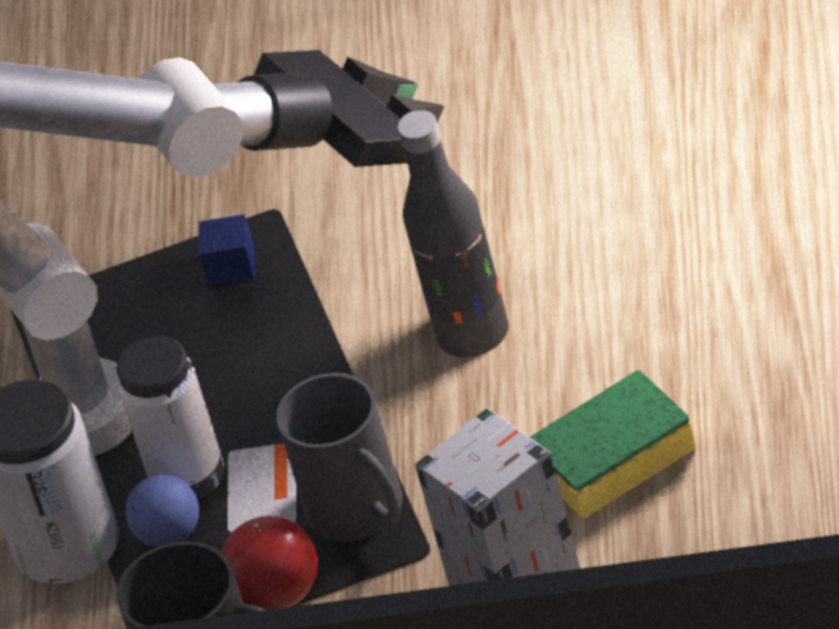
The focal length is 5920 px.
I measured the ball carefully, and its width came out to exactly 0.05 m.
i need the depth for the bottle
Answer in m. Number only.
4.23
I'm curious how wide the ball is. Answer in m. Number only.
0.05
